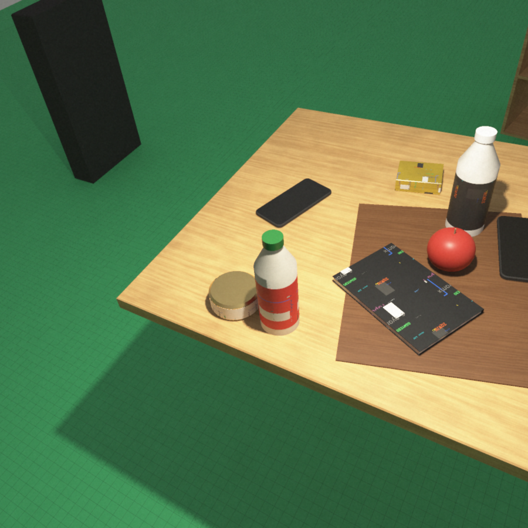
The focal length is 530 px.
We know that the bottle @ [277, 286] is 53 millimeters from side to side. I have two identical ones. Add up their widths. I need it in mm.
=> 106 millimetres
